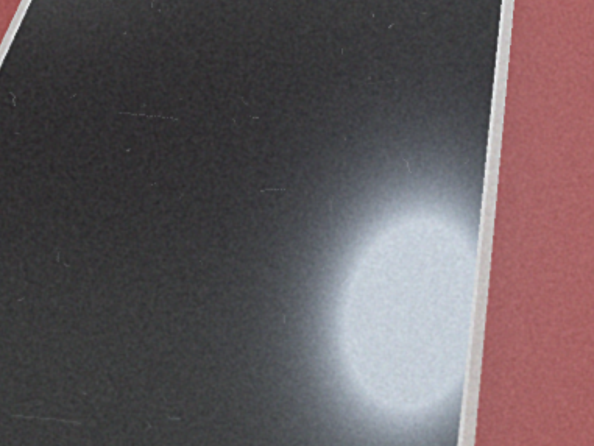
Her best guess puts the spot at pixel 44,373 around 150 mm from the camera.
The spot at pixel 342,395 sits 194 mm from the camera.
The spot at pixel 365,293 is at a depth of 206 mm.
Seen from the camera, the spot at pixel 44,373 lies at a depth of 192 mm.
